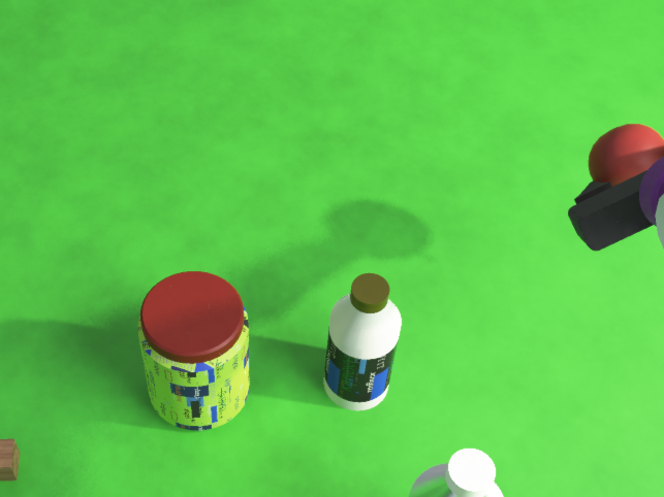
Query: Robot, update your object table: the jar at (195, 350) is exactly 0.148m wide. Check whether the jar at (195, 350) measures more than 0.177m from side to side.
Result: No
